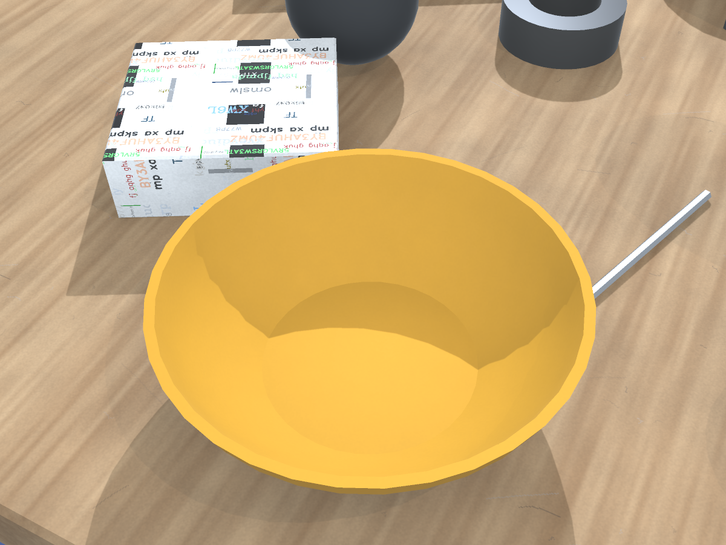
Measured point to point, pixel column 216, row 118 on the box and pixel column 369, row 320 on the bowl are 9.5 centimetres apart.
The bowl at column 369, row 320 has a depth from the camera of 27.4 centimetres.
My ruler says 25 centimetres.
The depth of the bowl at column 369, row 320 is 25 centimetres.
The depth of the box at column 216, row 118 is 28.2 centimetres.
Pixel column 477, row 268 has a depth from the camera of 25.1 centimetres.
